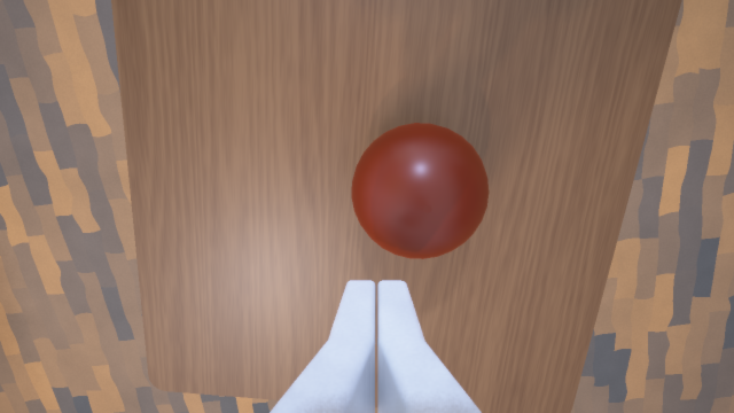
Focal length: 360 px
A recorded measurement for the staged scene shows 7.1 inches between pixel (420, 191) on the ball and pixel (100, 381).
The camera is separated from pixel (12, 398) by 6.9 inches.
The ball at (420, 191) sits 3.9 inches from the camera.
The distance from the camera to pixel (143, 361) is 6.6 inches.
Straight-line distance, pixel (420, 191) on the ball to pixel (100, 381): 7.1 inches.
